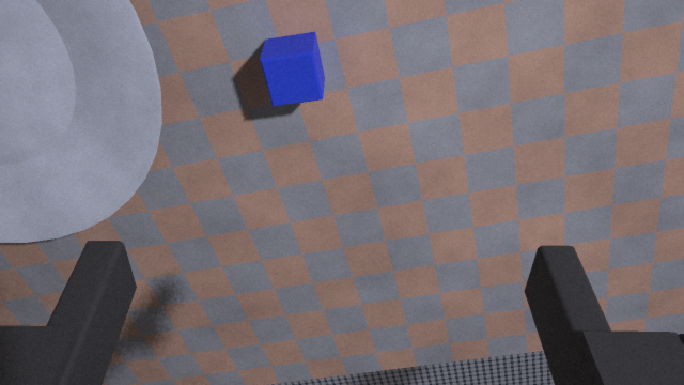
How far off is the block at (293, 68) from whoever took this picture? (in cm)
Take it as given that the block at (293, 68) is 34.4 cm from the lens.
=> 34.4
